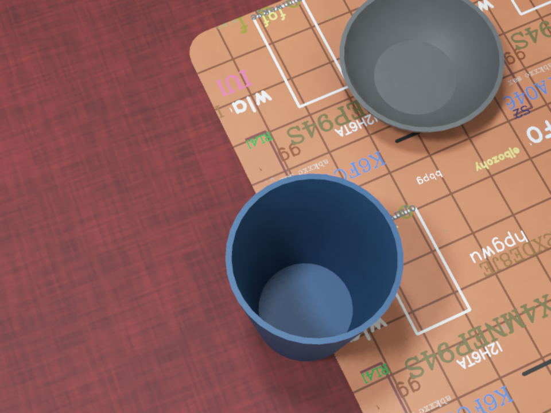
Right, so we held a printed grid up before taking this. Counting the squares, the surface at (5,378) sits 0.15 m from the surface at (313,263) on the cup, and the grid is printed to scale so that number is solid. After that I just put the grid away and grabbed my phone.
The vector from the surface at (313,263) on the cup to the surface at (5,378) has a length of 0.15 m.
